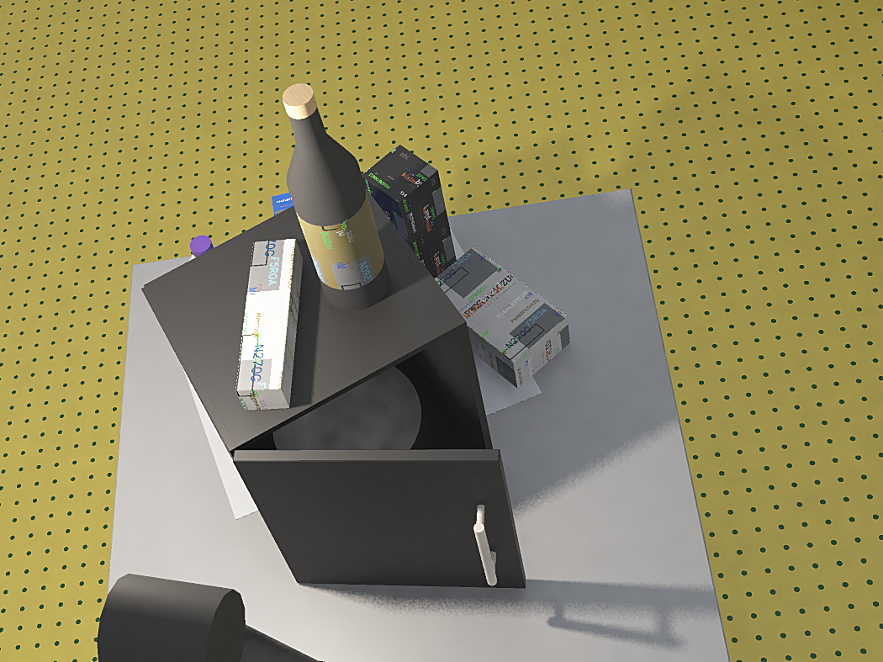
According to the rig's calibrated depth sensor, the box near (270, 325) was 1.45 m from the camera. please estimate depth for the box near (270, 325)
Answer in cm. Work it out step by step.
Distance ≈ 145.0 cm (given)
So the depth is 145.0 cm.
